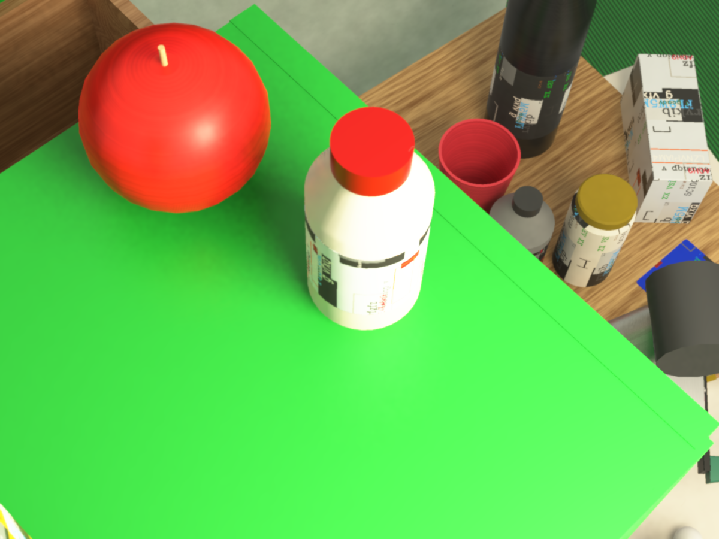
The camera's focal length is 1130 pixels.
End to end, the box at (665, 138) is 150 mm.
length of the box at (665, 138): 150 mm
